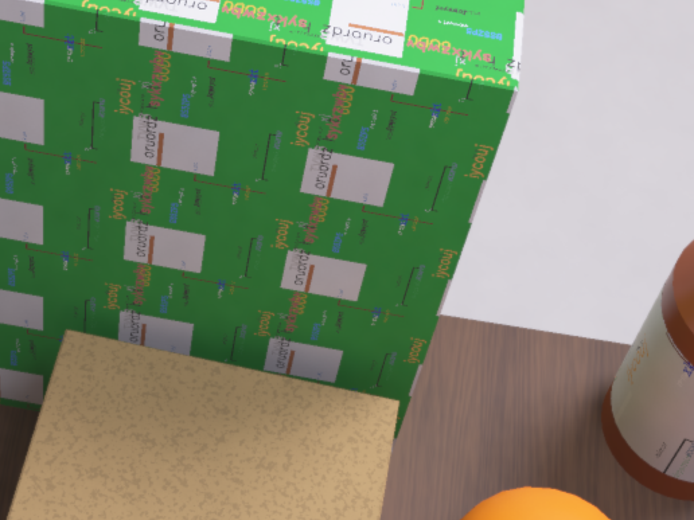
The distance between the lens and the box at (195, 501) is 0.547 metres.
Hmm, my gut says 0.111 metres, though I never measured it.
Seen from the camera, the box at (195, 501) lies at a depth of 0.547 metres.
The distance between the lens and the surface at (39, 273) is 0.568 metres.
